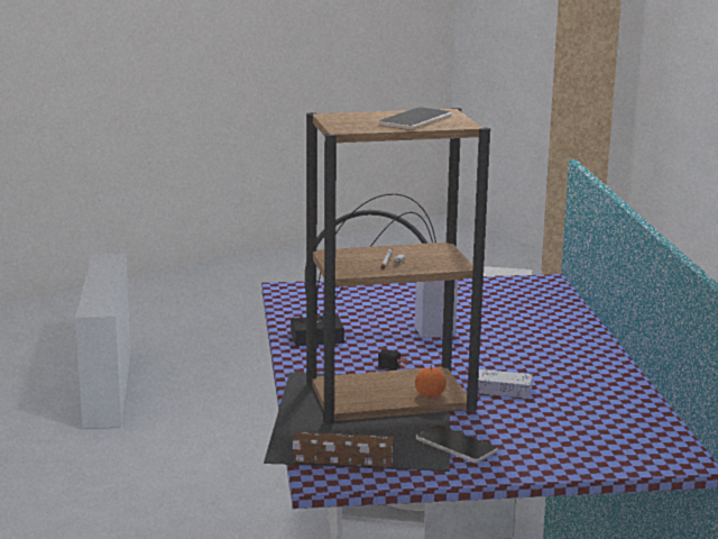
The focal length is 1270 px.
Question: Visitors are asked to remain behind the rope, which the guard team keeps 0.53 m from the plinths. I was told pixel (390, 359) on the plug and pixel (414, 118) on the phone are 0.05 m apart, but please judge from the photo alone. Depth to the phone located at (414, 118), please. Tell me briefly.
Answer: About 2.4 m from the camera.

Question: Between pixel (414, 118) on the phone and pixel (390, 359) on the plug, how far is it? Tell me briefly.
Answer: Estimated: 0.58 m.

